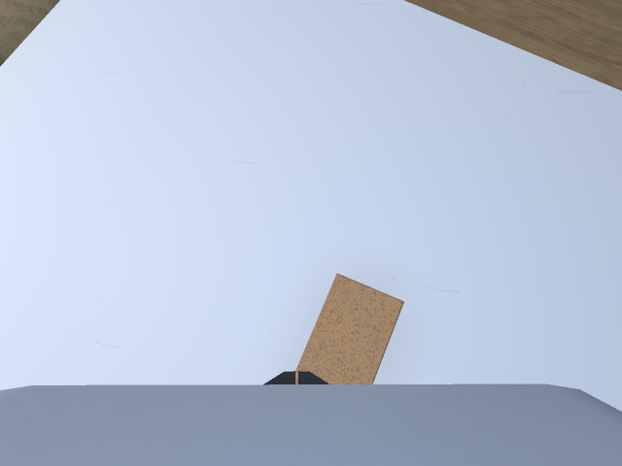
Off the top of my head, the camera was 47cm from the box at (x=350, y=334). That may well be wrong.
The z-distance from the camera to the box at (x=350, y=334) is 22cm.
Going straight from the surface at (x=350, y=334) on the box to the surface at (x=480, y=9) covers 168cm.
